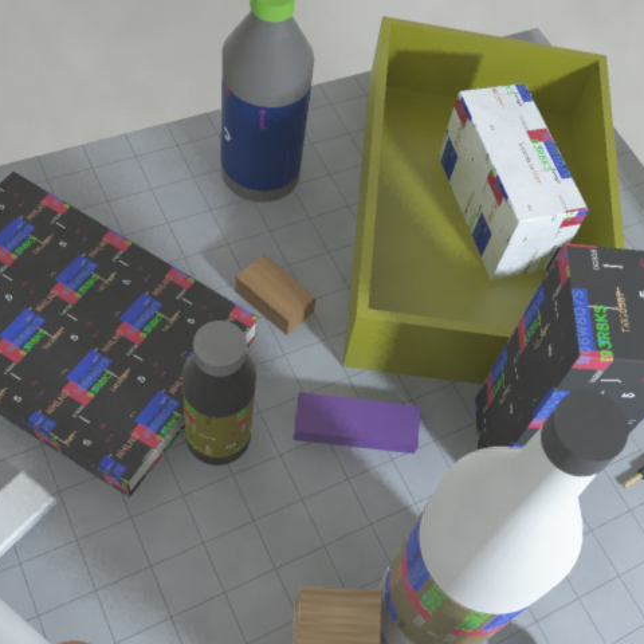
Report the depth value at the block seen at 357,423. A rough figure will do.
Close to 25 inches.
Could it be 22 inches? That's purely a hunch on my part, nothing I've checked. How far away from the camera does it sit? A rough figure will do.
About 25 inches from the camera.
